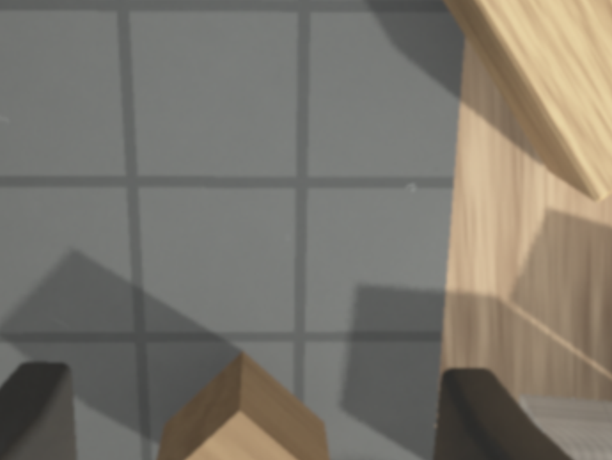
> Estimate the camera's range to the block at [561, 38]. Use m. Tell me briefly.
Looks like 0.164m.
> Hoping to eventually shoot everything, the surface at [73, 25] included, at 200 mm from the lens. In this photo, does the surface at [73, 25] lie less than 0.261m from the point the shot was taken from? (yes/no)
yes
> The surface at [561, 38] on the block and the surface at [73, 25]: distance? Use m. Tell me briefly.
roughly 0.113m
